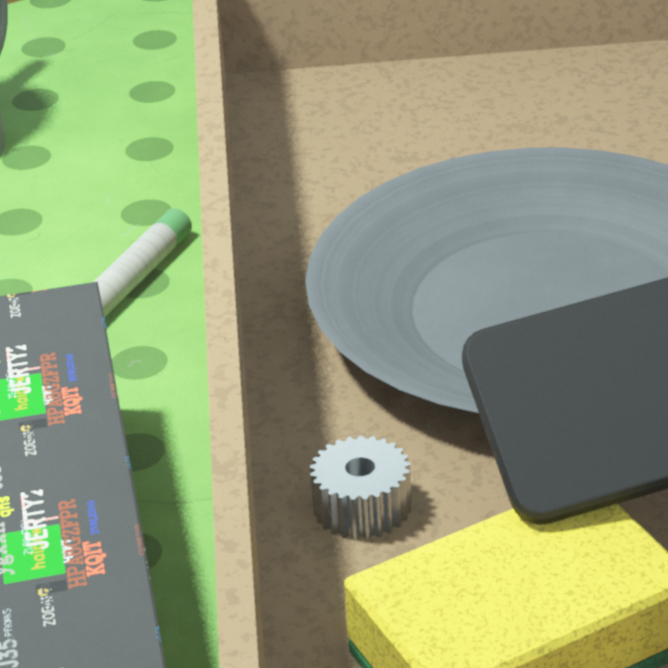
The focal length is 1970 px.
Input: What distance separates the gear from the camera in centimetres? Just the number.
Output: 67.2
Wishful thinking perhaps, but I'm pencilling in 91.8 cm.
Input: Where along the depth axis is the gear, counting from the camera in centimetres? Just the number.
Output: 67.2
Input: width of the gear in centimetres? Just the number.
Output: 3.3
